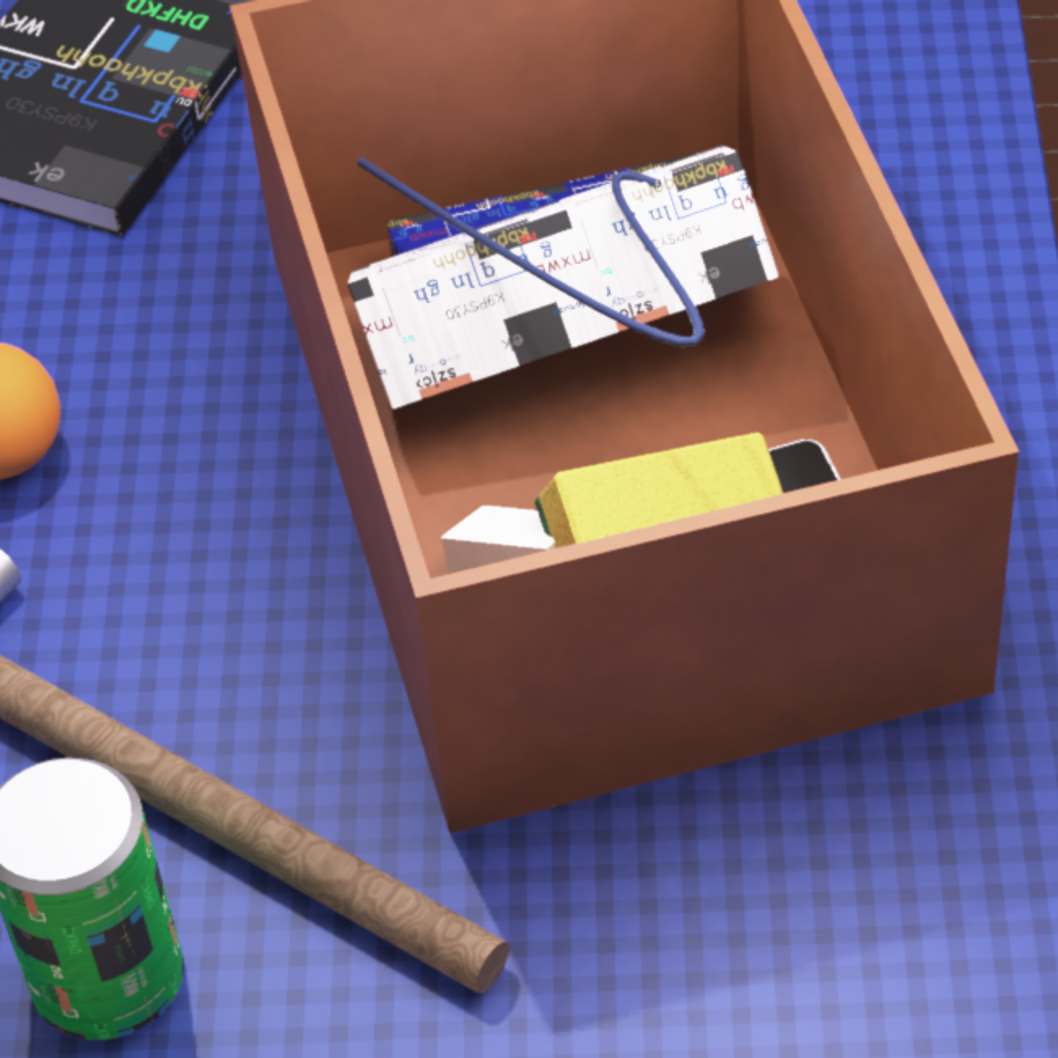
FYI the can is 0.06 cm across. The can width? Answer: That 0.06 cm doesn't fit this picture. I'd estimate 0.06 metres.
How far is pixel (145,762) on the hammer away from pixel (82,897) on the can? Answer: approximately 0.15 metres
